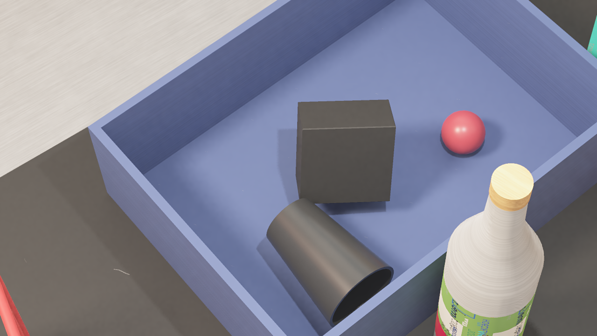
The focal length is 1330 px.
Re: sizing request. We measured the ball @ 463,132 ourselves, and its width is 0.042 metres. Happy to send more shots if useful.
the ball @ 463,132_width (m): 0.042
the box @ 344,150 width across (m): 0.089
